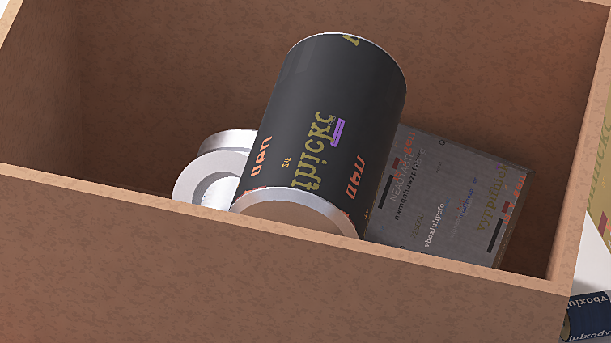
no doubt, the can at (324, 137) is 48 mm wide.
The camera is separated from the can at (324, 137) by 681 mm.
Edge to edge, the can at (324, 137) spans 48 mm.
